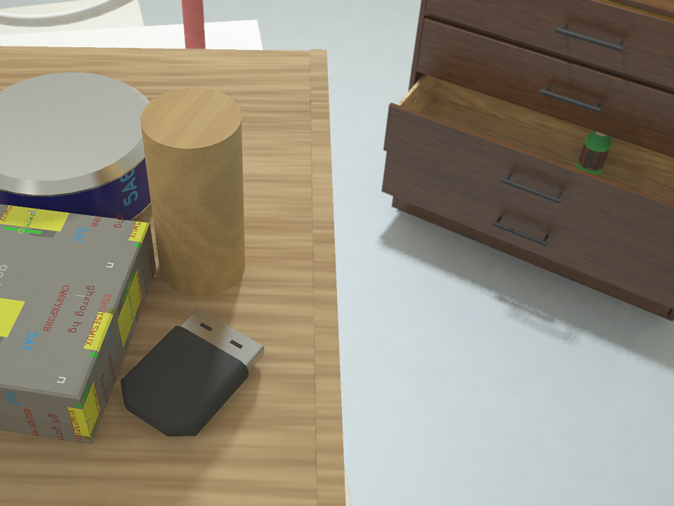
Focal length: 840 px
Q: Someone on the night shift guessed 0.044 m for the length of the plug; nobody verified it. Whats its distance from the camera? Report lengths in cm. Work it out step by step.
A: Actual span ≈ 4.9 cm
Edge pixels: (145, 422), (230, 326)
Apparent span = √((230 − 145)² + (422 − 326)²) = 128 px
Depth = focal length × actual span ÷ apparent span = 840 × 4.9 ÷ 128 = 32.2 cm
